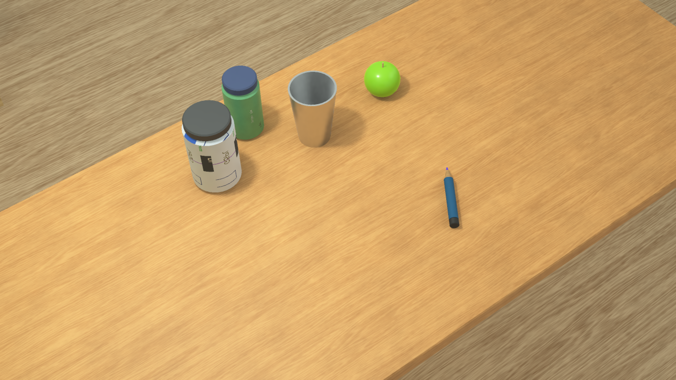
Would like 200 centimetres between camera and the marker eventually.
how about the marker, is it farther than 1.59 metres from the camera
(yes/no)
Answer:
No.
